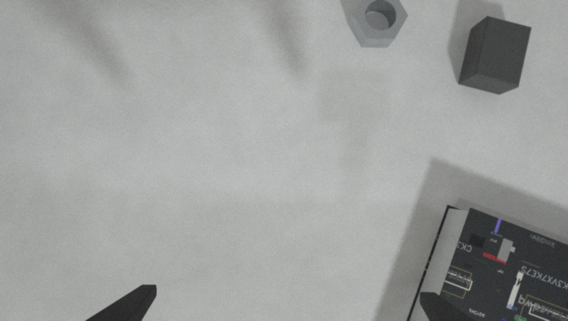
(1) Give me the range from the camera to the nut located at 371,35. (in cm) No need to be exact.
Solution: 25 centimetres
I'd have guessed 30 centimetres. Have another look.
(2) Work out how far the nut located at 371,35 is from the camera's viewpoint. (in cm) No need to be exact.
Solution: 25 centimetres
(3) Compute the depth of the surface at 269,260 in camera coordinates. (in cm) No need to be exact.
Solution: 26 centimetres
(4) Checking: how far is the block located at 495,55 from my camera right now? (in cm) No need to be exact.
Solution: 25 centimetres
